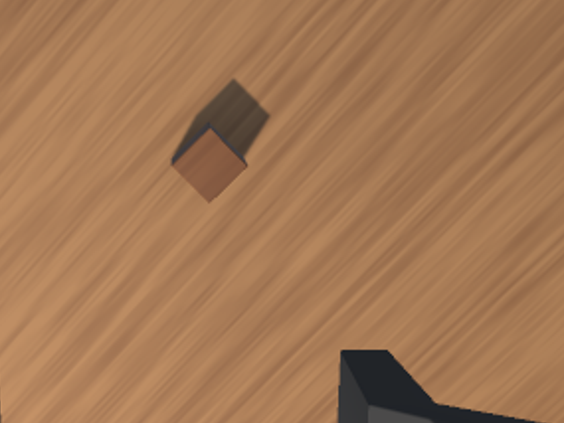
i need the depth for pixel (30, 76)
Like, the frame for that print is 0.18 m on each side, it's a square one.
0.388 m
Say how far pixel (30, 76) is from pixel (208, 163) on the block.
0.106 m
